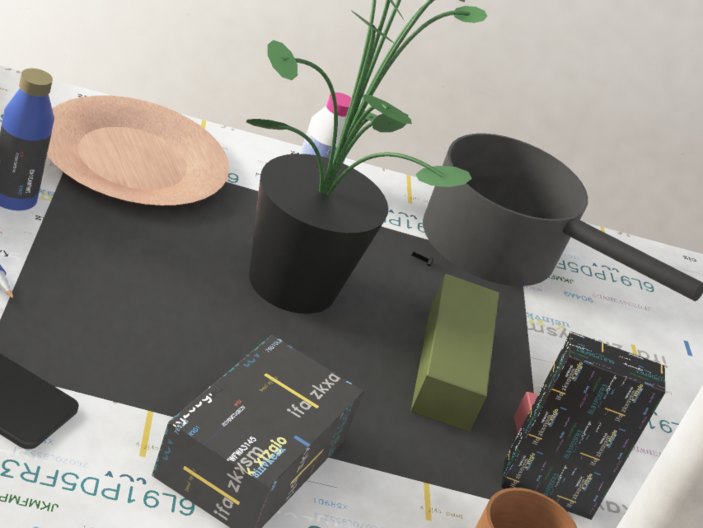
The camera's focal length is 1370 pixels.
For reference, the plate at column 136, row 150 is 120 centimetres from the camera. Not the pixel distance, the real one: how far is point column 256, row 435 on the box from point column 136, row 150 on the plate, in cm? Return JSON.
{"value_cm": 39.8}
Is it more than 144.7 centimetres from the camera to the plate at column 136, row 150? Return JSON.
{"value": false}
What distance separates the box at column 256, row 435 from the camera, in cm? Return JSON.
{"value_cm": 88.7}
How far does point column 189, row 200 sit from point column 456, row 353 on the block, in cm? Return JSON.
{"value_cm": 26.8}
